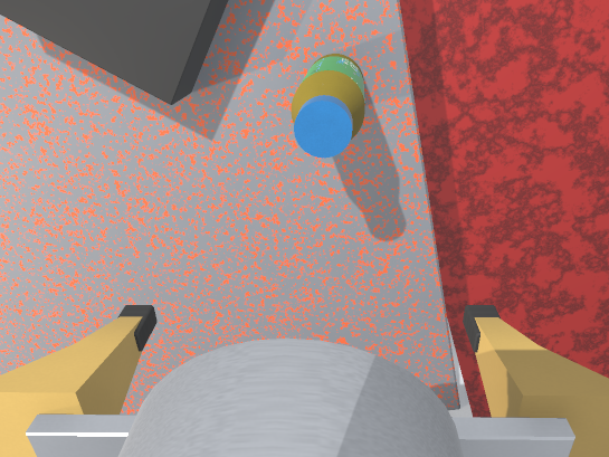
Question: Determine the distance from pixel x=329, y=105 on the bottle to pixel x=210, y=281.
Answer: 261 millimetres.

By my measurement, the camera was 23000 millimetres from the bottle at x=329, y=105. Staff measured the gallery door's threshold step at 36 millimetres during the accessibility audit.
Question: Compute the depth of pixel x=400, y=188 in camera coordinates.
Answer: 378 millimetres.

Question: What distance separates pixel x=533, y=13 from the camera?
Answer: 867 millimetres.

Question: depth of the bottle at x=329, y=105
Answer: It looks closer to 229 millimetres, so I'd double-check that 23000 millimetres.

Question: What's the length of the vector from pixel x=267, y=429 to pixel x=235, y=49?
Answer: 316 millimetres.

